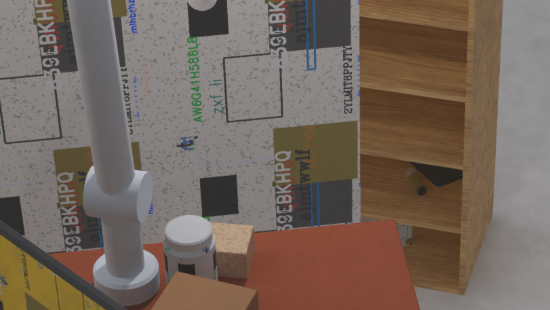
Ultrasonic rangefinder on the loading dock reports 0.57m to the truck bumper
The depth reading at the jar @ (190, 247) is 2.27m.
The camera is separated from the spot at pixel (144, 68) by 2.71m.
